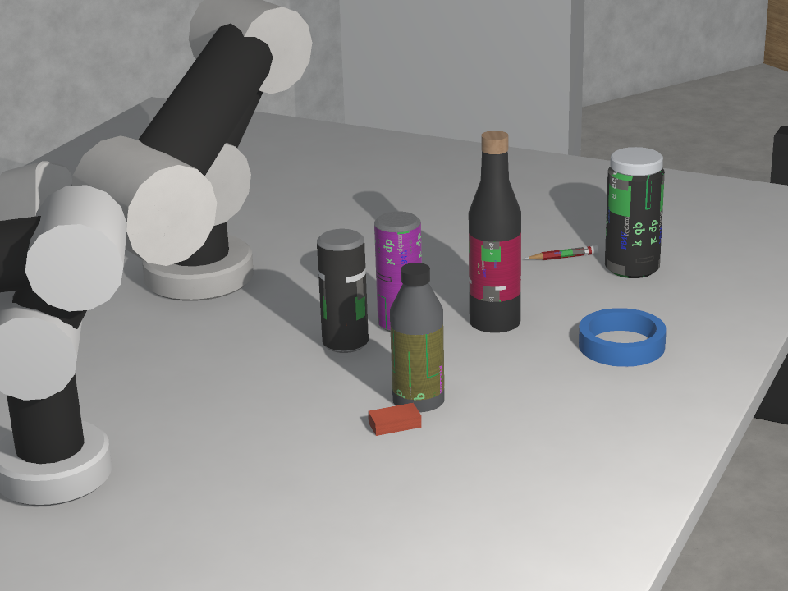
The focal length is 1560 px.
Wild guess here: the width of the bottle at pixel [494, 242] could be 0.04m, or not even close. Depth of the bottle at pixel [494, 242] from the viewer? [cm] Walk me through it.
Real size ≈ 5.8 cm
Edge pixels: (469, 231), (520, 231)
Size in pixels = 520 − 469 = 51 px
Depth = focal length × real size / size in pixels = 1560 × 5.8 / 51 = 177.4 cm
